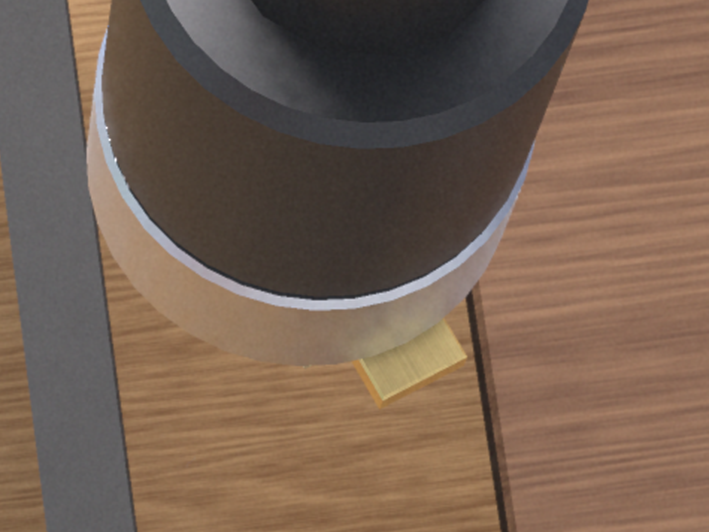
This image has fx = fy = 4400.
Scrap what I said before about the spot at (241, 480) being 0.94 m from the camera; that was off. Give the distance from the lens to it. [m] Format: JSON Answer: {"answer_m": 1.84}
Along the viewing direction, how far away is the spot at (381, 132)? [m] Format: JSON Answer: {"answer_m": 0.65}
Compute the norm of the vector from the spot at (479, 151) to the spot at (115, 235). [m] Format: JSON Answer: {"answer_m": 0.093}
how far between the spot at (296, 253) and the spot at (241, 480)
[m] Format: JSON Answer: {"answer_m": 1.148}
